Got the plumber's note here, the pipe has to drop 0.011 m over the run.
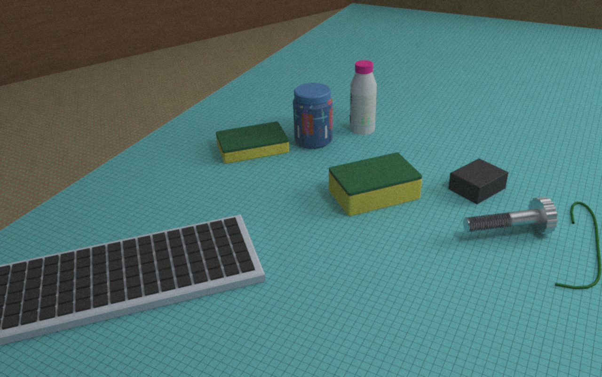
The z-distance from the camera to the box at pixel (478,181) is 0.8 m.
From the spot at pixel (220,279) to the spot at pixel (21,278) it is 0.24 m.
